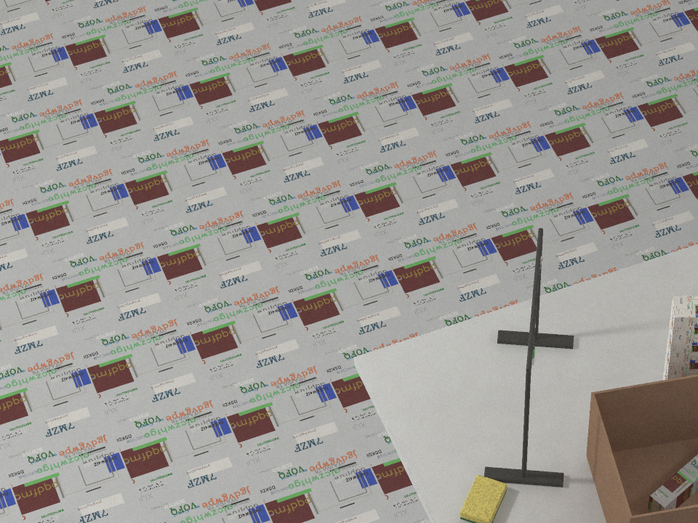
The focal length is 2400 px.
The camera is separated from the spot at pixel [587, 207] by 645 cm.
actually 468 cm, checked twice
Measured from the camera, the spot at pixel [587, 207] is 468 cm away.
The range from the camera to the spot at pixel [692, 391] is 346 cm.
